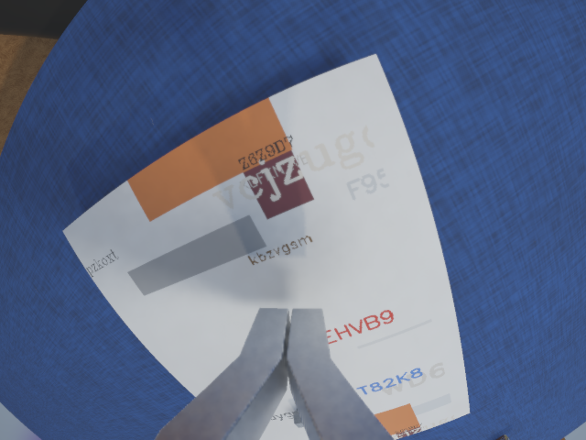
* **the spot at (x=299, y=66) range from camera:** 97 millimetres
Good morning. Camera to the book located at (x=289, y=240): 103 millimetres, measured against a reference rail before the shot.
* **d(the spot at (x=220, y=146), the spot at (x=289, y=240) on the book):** 40 millimetres
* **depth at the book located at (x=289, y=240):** 103 millimetres
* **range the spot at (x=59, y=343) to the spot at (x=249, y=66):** 255 millimetres
